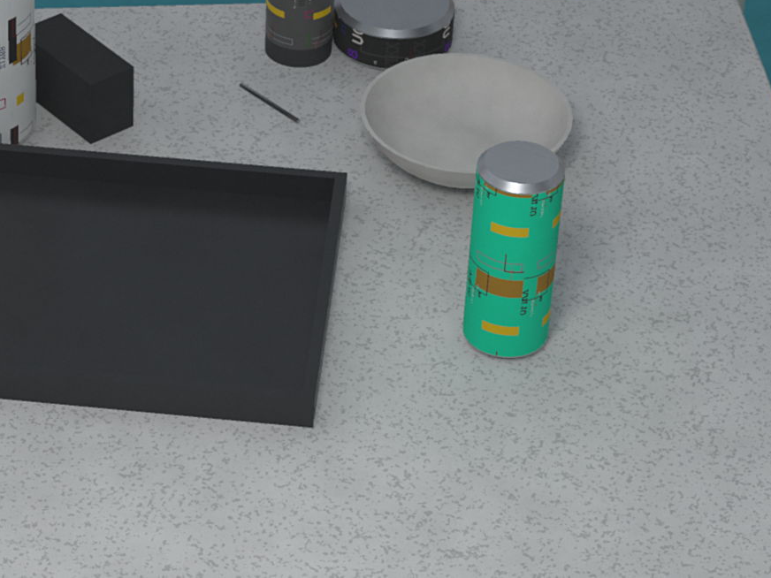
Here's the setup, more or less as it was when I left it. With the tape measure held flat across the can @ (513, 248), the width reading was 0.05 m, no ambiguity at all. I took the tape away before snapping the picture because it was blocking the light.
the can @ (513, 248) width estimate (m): 0.05
